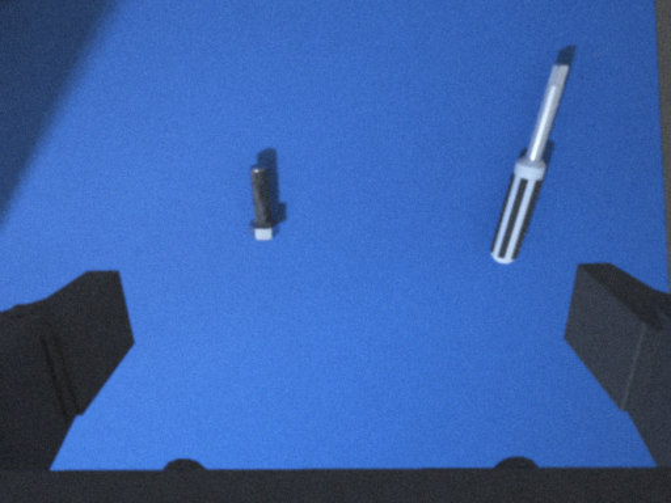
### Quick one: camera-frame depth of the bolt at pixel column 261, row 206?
About 26.6 cm.

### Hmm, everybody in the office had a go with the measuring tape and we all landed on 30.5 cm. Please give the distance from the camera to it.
30.5 cm.

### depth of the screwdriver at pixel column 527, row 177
About 30.7 cm.

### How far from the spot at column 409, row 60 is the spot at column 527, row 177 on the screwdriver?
About 10.8 cm.

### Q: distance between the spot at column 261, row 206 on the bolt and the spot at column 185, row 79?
About 8.7 cm.

